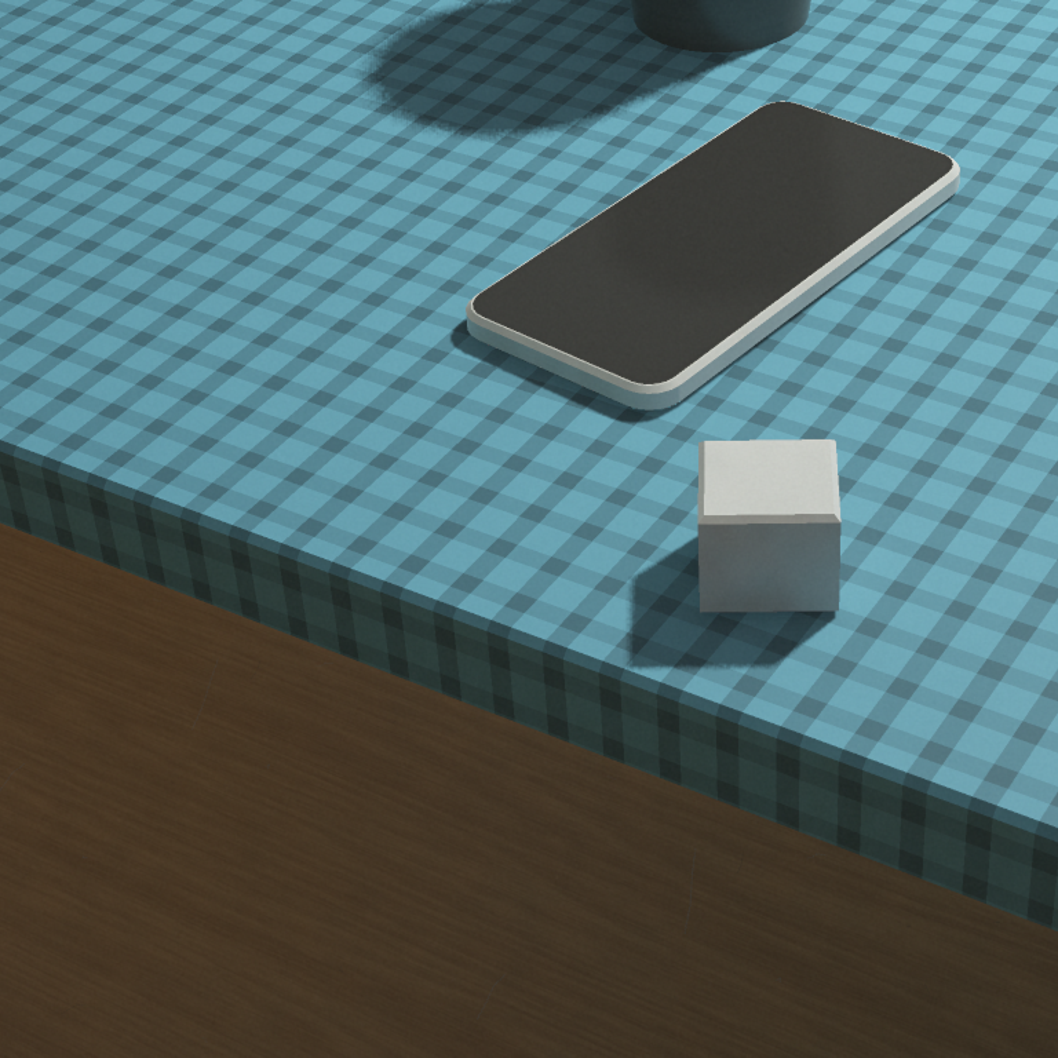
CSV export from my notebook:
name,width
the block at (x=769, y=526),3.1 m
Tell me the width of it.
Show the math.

3.1 m can't be right, so I'll go by the picture.
Depth ≈ 54.3 cm
Opposite edges: (699, 527), (839, 525)
Size in pixels = sqrt((839 - 699)^2 + (527 - 525)^2) = 140 px
Focal length ≈ 2430 px
Actual size = depth * size in pixels / focal length = 54.3 * 140 / 2430 = 3.1 cm
